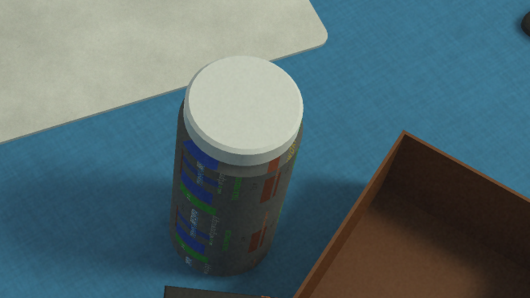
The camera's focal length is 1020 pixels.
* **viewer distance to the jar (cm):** 51
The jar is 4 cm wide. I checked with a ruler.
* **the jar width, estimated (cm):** 4
